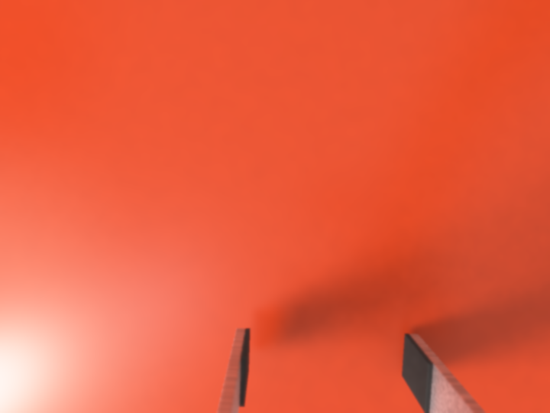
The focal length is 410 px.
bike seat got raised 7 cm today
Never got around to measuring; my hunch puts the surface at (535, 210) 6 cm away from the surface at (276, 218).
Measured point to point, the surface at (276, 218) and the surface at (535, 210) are 8 cm apart.
